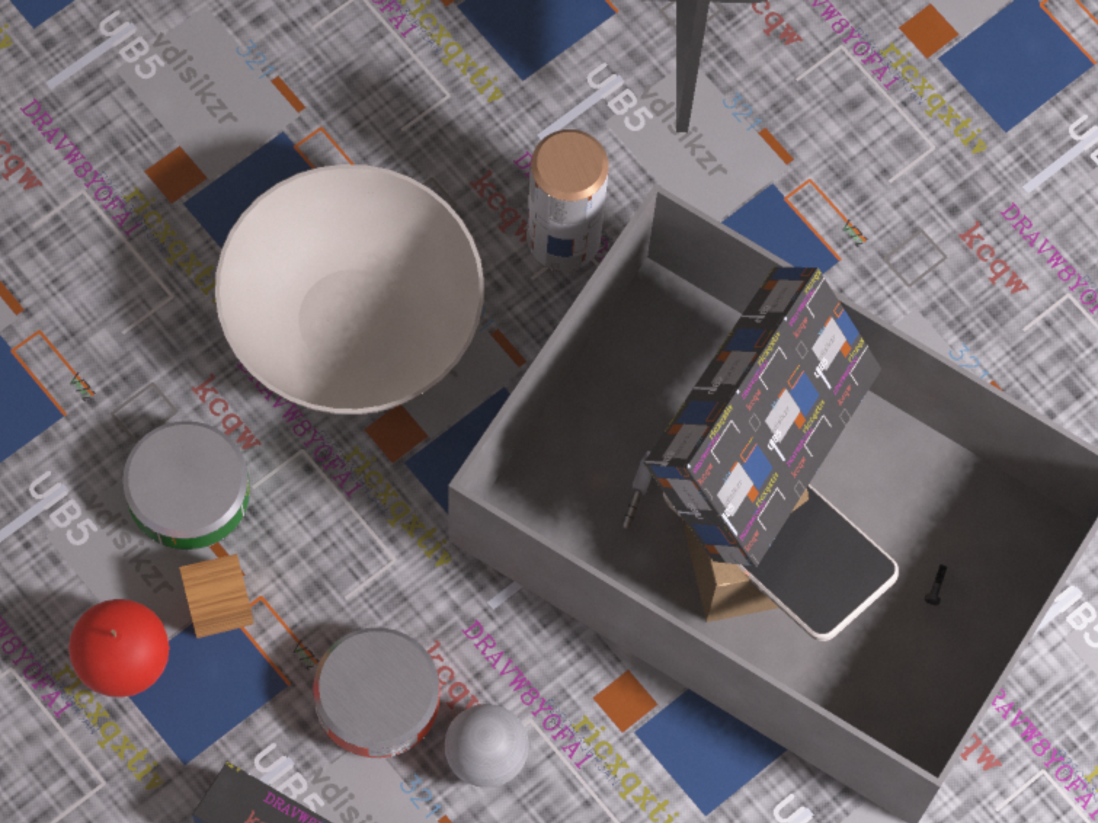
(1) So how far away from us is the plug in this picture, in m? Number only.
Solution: 2.3
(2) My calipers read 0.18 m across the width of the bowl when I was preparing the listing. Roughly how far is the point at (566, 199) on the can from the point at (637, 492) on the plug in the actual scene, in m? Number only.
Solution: 0.21
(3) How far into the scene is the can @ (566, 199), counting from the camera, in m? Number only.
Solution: 2.24
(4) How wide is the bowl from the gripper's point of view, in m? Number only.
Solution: 0.18
